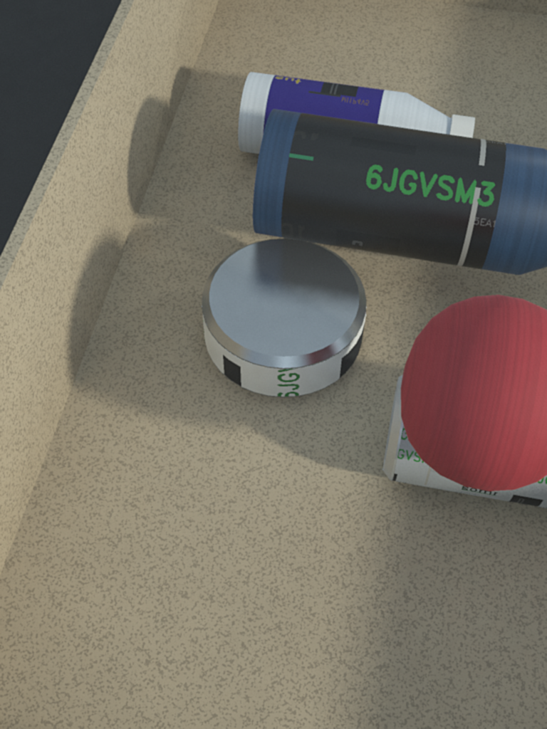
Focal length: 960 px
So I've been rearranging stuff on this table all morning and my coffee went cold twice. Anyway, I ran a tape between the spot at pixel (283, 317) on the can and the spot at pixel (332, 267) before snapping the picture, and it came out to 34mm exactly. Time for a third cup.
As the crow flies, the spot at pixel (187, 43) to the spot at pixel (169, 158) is 68mm.
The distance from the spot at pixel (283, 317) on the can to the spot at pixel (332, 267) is 34mm.
